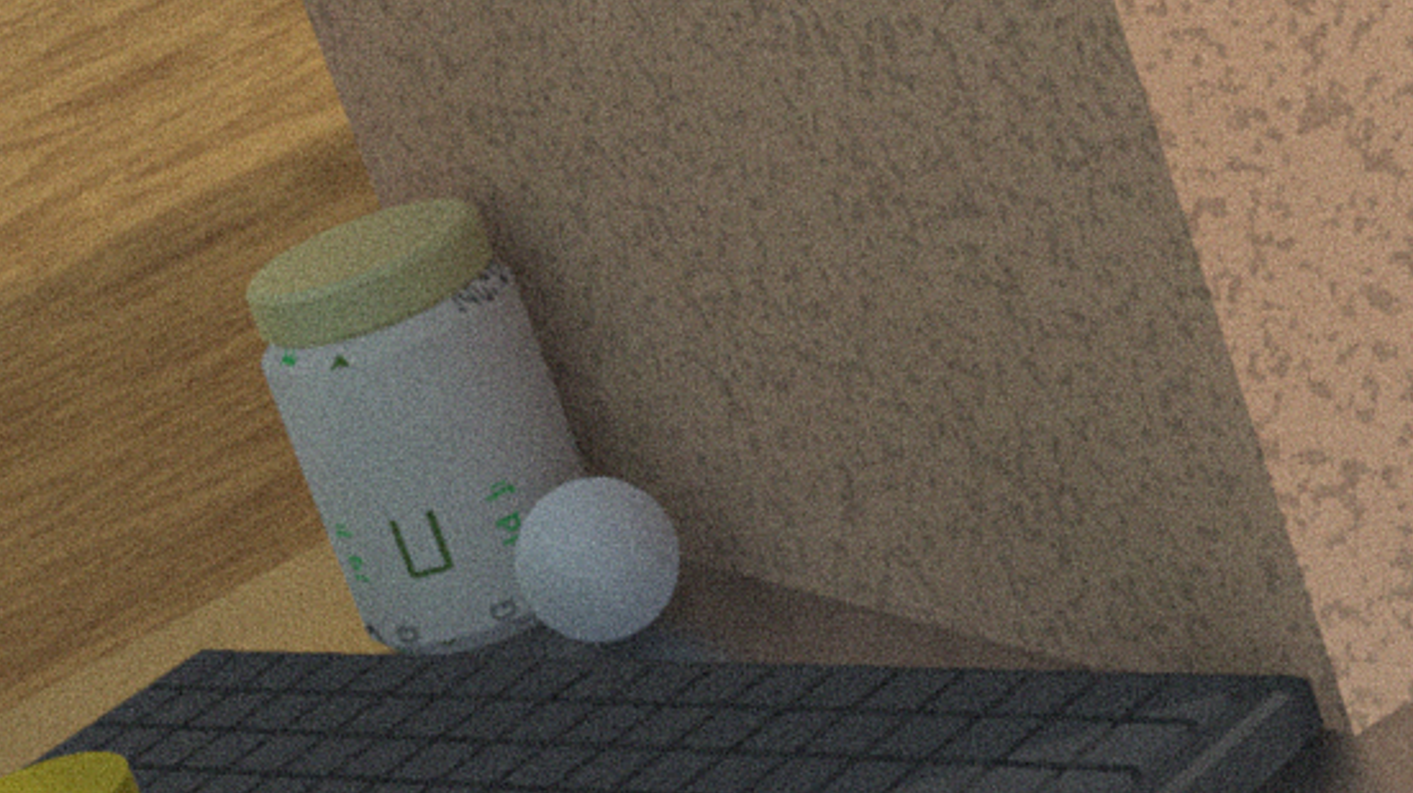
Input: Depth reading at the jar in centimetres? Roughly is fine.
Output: Approx. 109 cm
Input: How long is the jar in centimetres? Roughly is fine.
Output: Approx. 11 cm
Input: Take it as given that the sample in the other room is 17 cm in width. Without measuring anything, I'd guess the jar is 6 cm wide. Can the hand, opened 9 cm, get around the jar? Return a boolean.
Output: True
